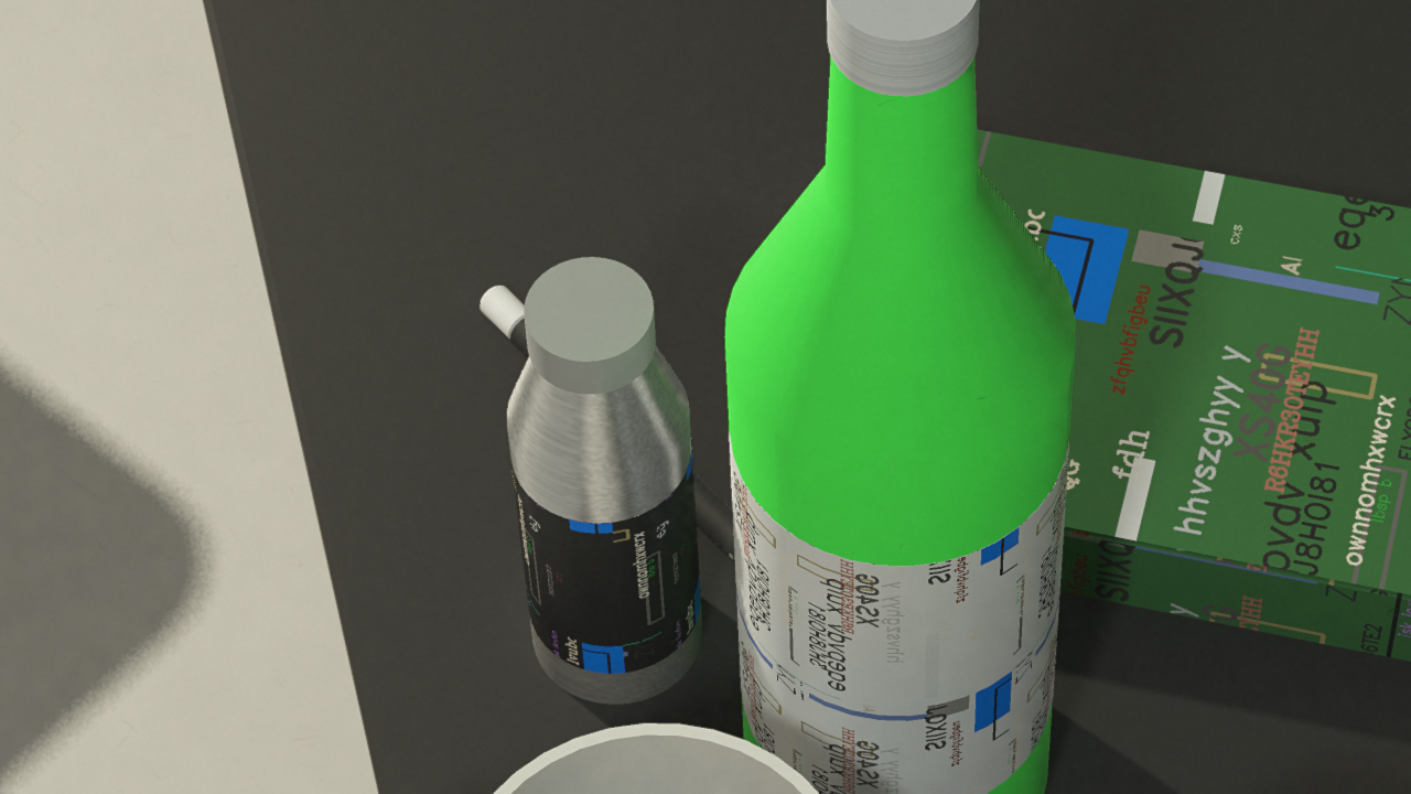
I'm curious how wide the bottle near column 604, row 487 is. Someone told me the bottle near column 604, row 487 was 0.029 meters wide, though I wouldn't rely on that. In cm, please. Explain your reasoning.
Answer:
Depth ≈ 105.3 cm
Edges: (513, 487), (693, 474)
Size in pixels = √((693 - 513)² + (487 - 474)²) = 180 px
Focal length ≈ 4380 px
Physical size = depth × size in pixels / focal length = 105.3 × 180 / 4380 = 4.3 cm
